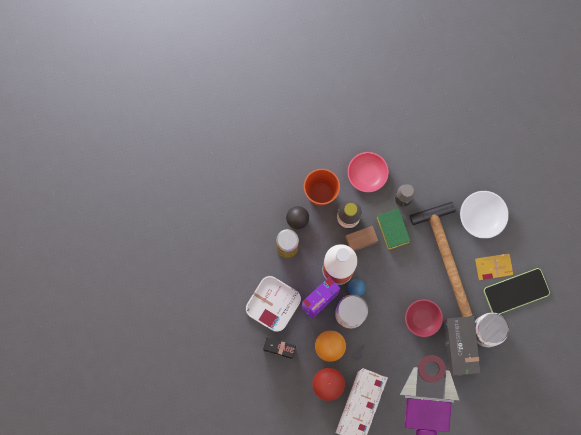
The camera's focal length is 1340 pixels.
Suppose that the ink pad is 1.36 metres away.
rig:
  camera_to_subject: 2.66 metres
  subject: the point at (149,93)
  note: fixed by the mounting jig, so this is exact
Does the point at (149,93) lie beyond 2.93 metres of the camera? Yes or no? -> no
